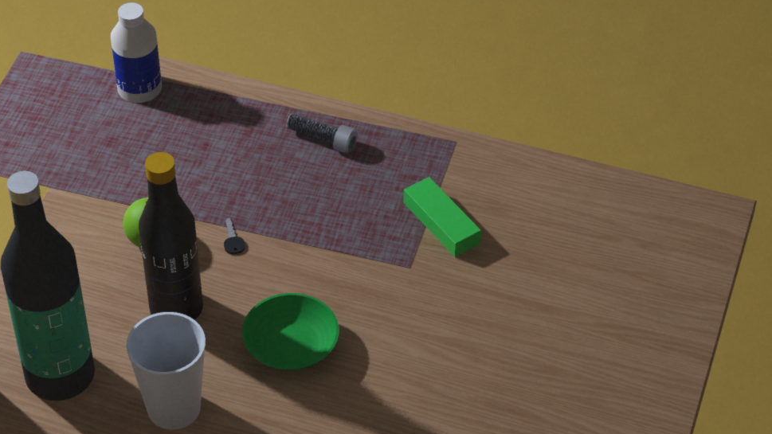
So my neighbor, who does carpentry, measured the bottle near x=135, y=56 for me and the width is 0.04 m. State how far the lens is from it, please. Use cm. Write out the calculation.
True size ≈ 4.0 cm (from the question)
Edge pixels: (113, 55), (157, 50)
Size in pixels = sqrt((157 - 113)^2 + (55 - 50)^2) = 44 px
Focal length ≈ 1870 px
Depth = focal length * true size / size in pixels = 1870 * 4.0 / 44 = 170.0 cm
